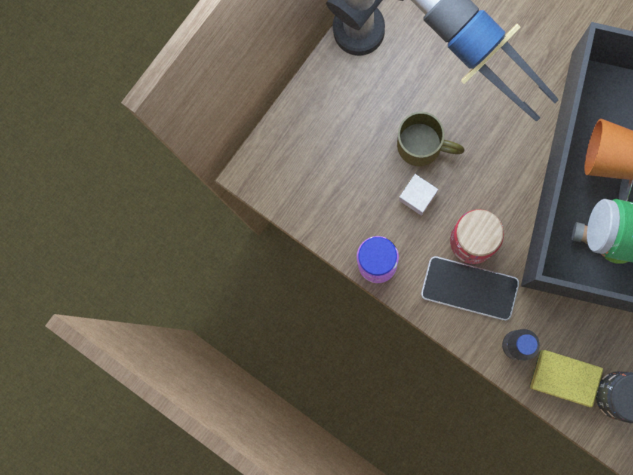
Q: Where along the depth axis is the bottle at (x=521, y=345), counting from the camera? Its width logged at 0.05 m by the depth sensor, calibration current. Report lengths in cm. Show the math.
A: True size: about 5.0 cm (as stated)
Opposite edges: (521, 329), (521, 359)
Size in the image = 359 - 329 = 30 px
Focal length: about 1120 px
Distance = focal length * true size / size in the image = 1120 * 5.0 / 30 = 186.7 cm
